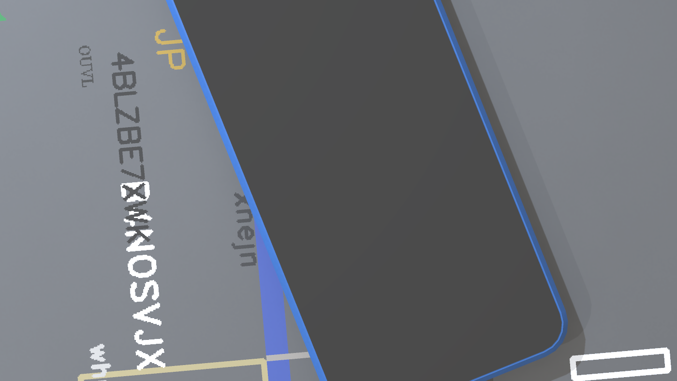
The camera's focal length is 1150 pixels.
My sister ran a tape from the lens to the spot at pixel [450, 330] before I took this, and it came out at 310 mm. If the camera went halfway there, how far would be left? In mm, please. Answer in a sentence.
It works out to 155 millimetres.

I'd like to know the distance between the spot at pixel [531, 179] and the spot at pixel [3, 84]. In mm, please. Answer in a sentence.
From the spot at pixel [531, 179] to the spot at pixel [3, 84] it is 149 millimetres.

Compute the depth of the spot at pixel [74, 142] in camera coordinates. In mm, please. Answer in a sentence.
The depth of the spot at pixel [74, 142] is 318 millimetres.

